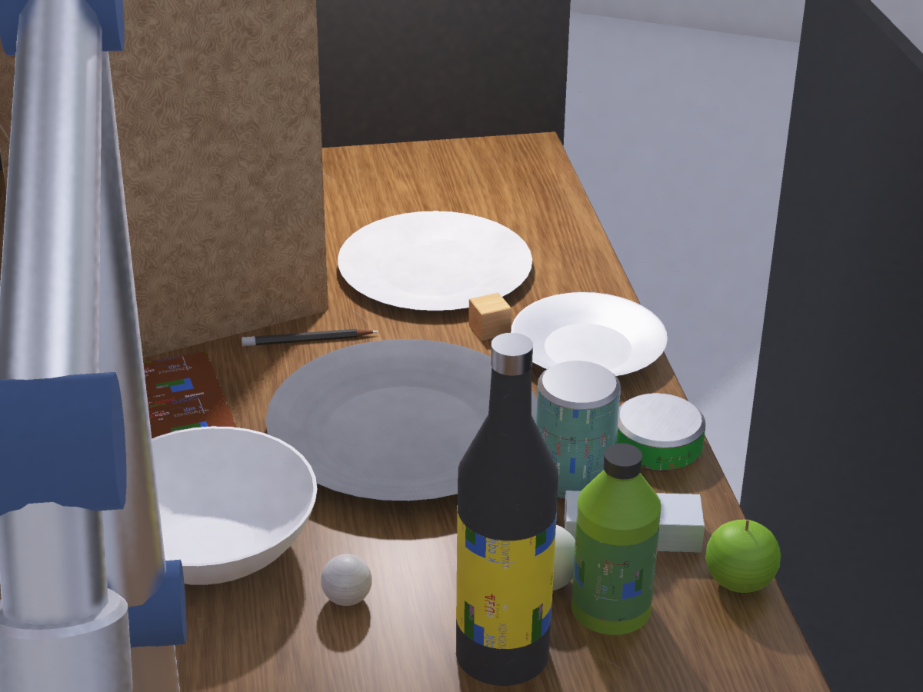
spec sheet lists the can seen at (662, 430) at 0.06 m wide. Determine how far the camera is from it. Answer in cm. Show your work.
Actual span ≈ 6.0 cm, as given
Endpoints: (618, 432), (704, 432)
Span in the image = 704 - 618 = 86 px
Focal length ≈ 1680 px
Depth = focal length · actual span / span in the image = 1680 · 6.0 / 86 = 117.2 cm
